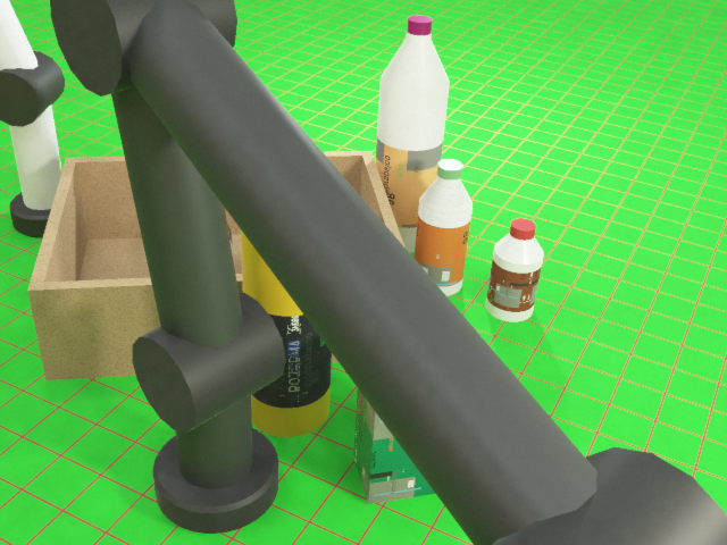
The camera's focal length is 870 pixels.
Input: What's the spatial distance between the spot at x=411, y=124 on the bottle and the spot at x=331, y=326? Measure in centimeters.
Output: 67.7
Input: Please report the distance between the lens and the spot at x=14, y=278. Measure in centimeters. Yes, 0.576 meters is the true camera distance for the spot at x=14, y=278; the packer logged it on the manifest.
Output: 57.6
